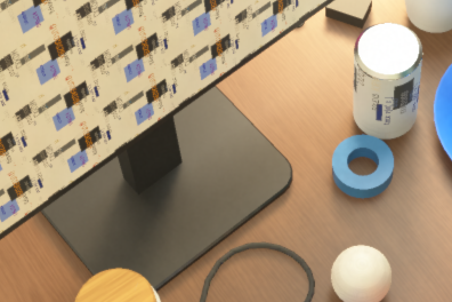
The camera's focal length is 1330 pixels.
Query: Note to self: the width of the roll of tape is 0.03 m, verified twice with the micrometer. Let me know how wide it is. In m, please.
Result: 0.03 m
